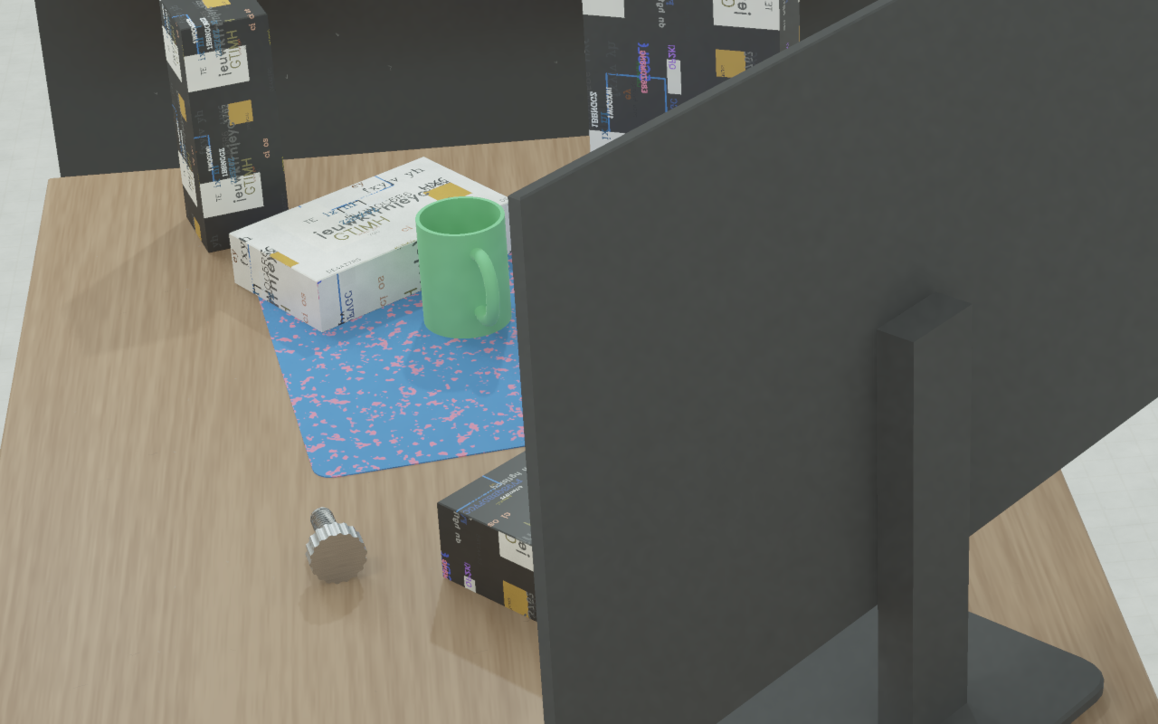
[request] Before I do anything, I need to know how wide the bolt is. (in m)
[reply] 0.04 m
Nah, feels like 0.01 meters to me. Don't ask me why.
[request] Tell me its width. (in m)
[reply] 0.04 m
